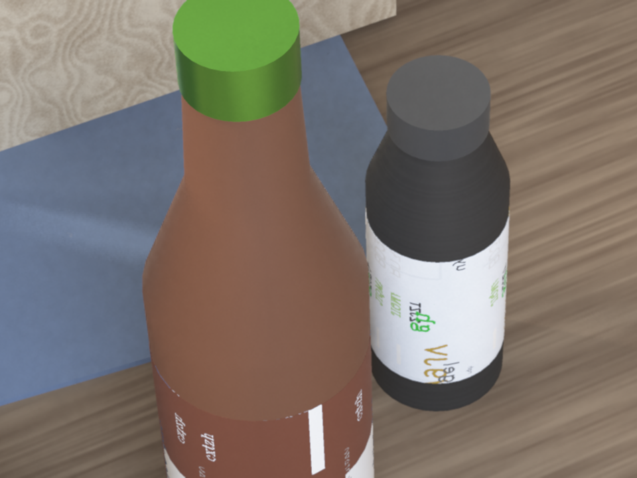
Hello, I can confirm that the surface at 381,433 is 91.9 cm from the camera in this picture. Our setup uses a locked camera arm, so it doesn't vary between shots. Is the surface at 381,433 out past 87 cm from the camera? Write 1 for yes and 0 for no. 1
